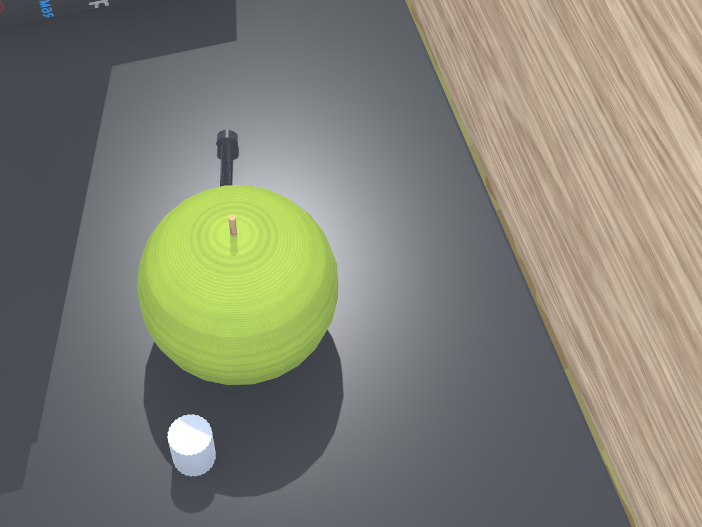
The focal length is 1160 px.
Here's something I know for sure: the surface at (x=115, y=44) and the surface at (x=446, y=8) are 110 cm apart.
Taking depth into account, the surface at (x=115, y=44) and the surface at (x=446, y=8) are 110 cm apart.
